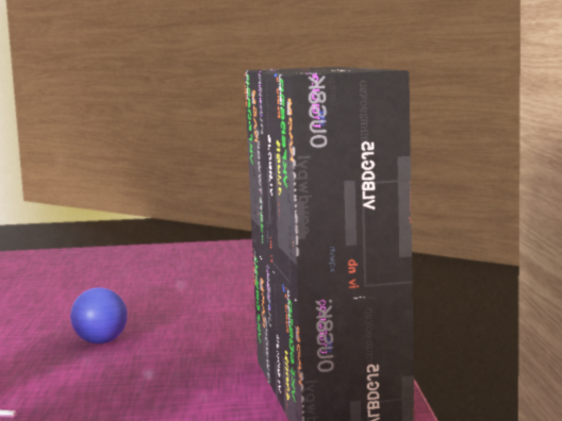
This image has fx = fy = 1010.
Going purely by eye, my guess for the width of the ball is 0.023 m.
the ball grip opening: 0.039 m
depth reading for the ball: 0.699 m
